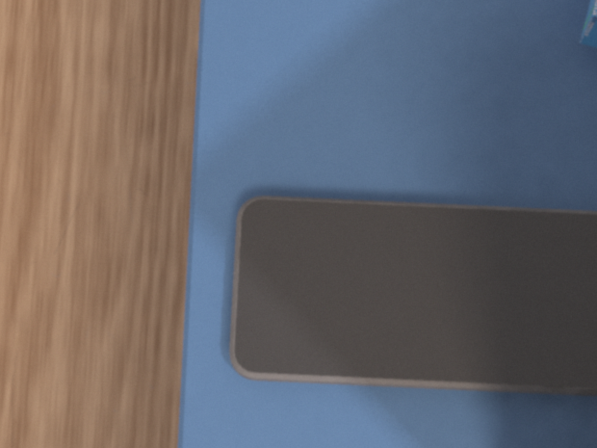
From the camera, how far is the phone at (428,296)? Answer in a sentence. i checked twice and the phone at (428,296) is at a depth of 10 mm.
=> 10 mm can't be right. It looks like about 644 mm.
